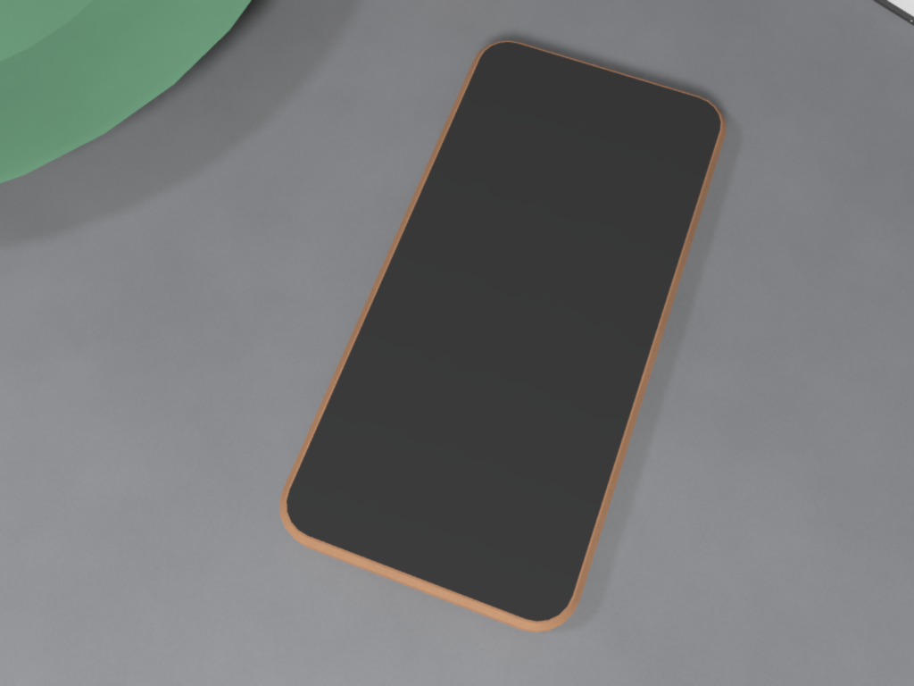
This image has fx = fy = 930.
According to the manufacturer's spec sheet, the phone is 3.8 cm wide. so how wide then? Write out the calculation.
True size = 3.8 cm (from the question)
So the width is 3.8 cm.
